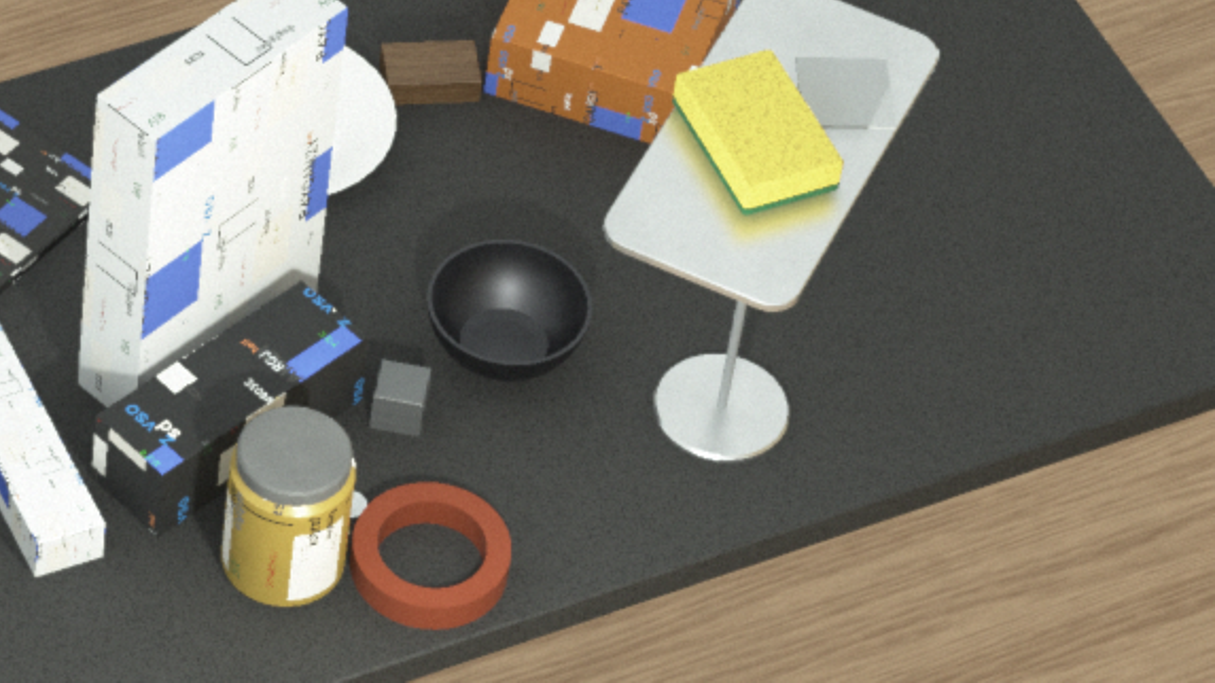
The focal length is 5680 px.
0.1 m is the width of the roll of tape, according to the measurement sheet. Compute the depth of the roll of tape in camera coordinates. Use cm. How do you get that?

Real span = 10.0 cm, as given
Edges: (353, 545), (507, 567)
Span in pixels = sqrt((507 - 353)**2 + (567 - 545)**2) = 156 px
Distance from the camera = focal length * real span / span in pixels = 5680 * 10.0 / 156 = 364.1 cm
